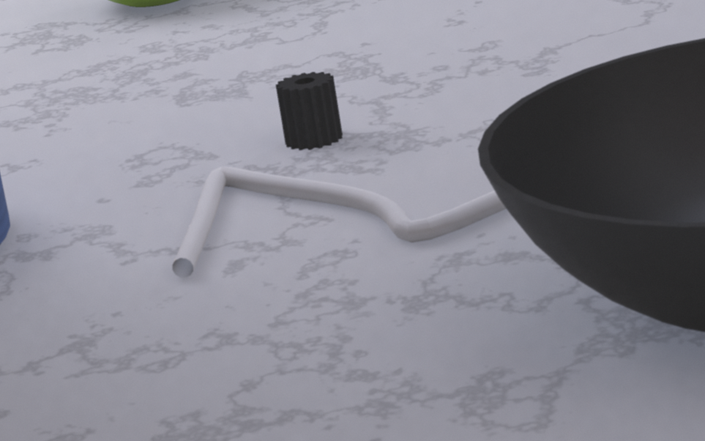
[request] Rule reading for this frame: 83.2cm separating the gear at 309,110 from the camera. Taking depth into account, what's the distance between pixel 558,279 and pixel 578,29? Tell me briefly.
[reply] Straight line: 23.8cm.
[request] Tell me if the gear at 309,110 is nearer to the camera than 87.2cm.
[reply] yep
